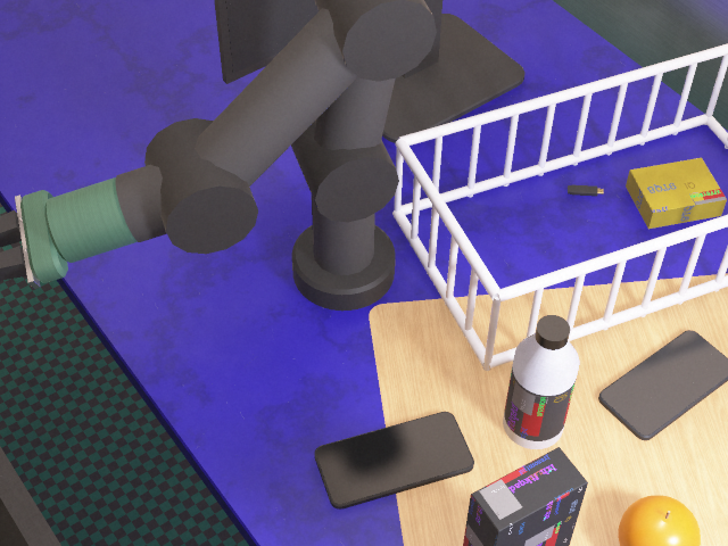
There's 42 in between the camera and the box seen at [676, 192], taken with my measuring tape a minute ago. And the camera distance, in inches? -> 42 in
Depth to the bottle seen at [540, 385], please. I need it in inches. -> about 33.6 in
